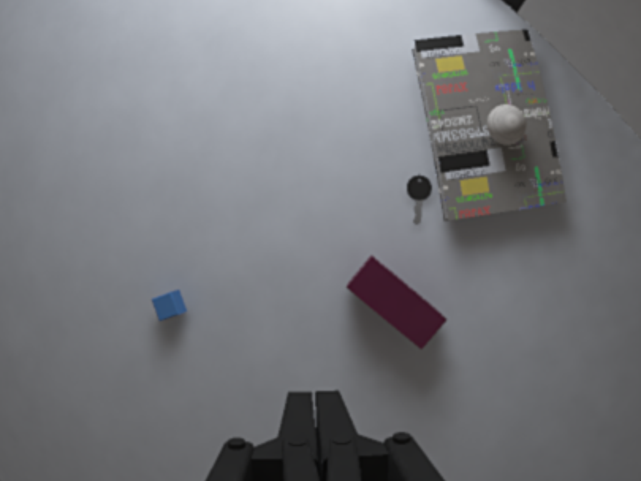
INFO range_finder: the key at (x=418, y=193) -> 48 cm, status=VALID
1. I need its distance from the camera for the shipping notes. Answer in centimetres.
48 cm
